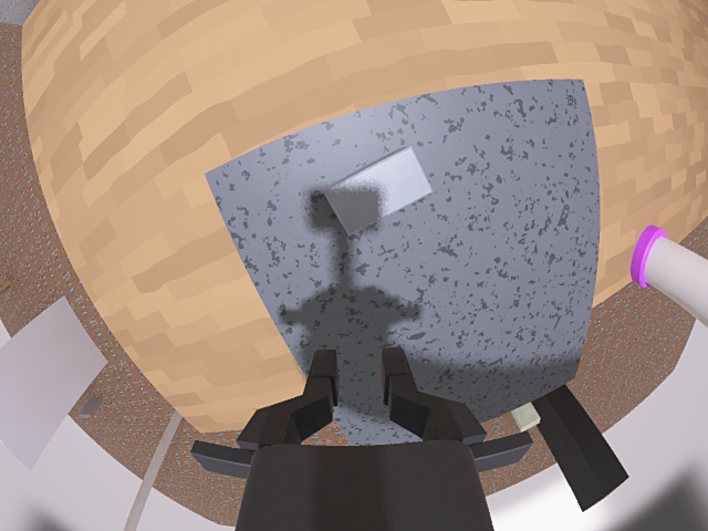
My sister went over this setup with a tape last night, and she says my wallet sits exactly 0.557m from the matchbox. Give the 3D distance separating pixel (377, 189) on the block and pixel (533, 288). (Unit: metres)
0.199
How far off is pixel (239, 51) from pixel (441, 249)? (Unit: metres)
0.232
